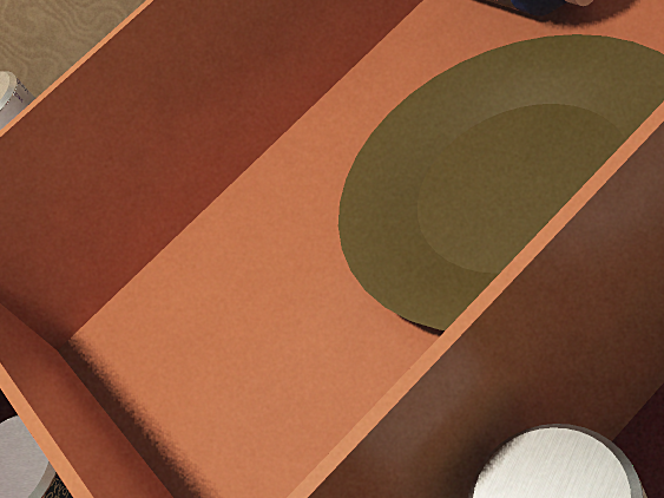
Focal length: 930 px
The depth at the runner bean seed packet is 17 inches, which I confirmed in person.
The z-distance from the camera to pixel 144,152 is 28 inches.
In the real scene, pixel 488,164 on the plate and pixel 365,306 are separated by 5.3 inches, point to point.
